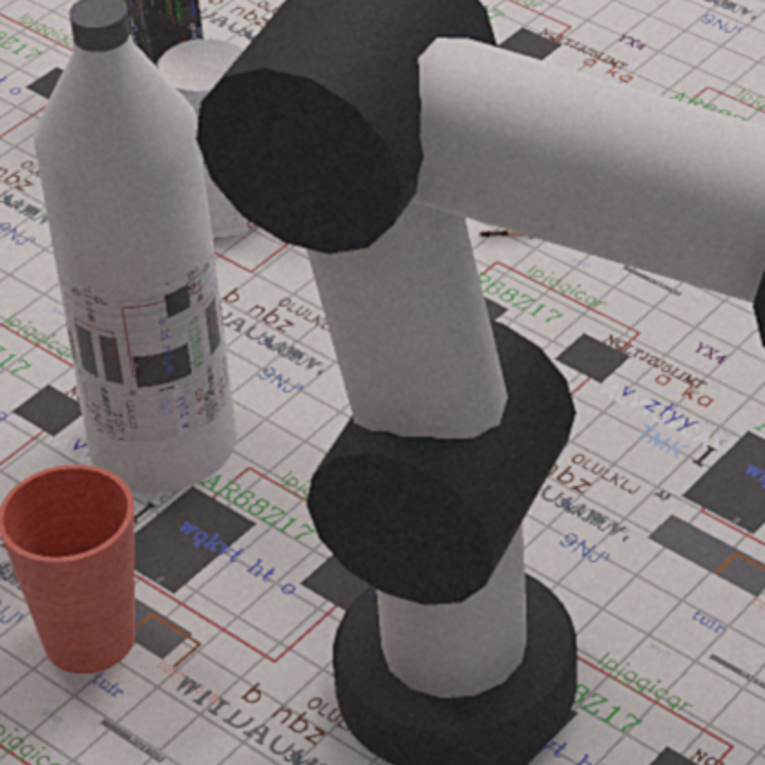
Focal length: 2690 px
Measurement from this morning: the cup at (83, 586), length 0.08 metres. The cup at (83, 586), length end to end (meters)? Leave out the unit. 0.08
